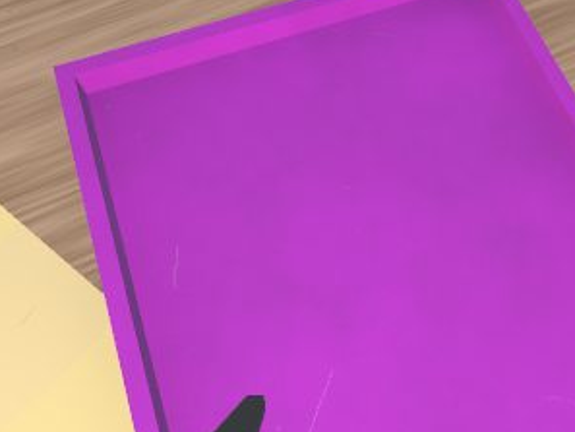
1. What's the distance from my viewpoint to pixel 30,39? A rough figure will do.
Its depth is about 29 cm.
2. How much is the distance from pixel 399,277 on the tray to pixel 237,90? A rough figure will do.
Approximately 9 cm.
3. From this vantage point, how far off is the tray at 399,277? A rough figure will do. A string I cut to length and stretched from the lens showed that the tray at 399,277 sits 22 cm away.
The answer is 22 cm.
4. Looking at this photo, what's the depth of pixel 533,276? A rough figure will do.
21 cm.
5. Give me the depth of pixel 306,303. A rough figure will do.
It's 22 cm away.
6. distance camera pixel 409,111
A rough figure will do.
It's 25 cm away.
